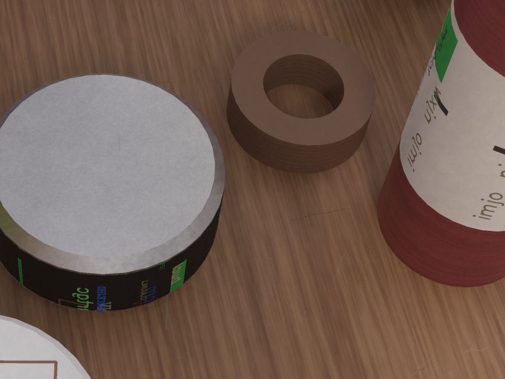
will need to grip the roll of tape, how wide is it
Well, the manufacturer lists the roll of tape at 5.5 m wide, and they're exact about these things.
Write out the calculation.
5.5 m can't be right, so I'll go by the picture.
Depth ≈ 45.6 cm
Endpoints: (230, 83), (369, 121)
Apparent size = sqrt((369 - 230)^2 + (121 - 83)^2) = 144 px
Focal length ≈ 1180 px
Physical size = depth * apparent size / focal length = 45.6 * 144 / 1180 = 5.6 cm
